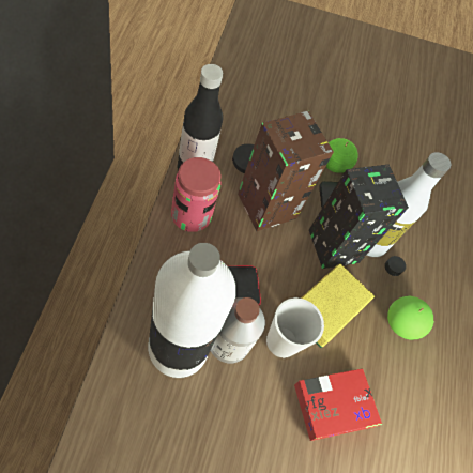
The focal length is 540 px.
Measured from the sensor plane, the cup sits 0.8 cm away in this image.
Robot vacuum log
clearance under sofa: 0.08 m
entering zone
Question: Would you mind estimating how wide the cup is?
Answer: 0.09 m

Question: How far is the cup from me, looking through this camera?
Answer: That 0.8 cm doesn't fit this picture. I'd estimate 0.8 m.

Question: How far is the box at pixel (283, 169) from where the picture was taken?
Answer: 0.75 m

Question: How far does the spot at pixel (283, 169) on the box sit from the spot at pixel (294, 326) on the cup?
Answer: 0.24 m

